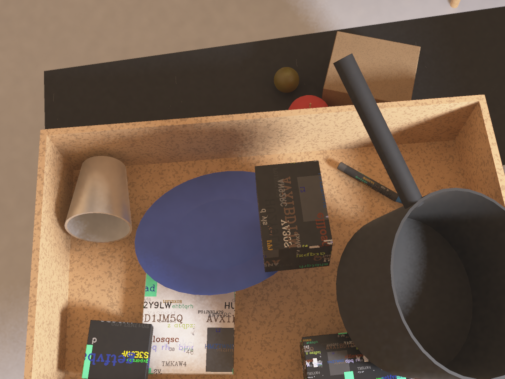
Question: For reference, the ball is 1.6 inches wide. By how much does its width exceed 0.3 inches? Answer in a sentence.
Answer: Going by the figure you gave, it's 1.3 inches.

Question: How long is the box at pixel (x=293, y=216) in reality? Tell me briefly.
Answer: 5.4 inches end to end.

